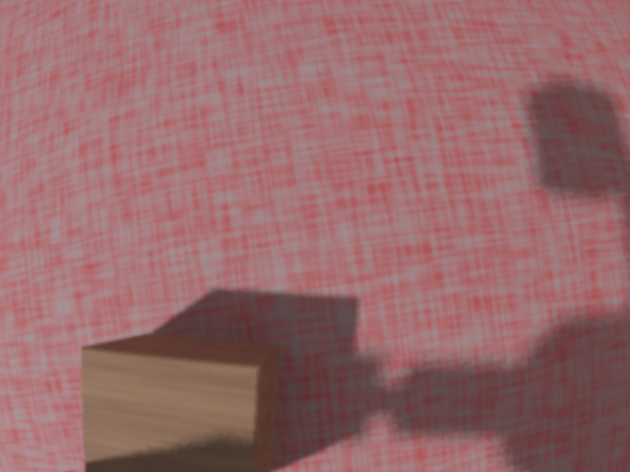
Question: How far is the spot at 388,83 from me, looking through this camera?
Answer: approximately 17.2 centimetres

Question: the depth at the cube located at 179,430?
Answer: approximately 10.2 centimetres

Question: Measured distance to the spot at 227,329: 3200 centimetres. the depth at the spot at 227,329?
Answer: 3200 centimetres can't be right. It looks like about 15.8 centimetres.

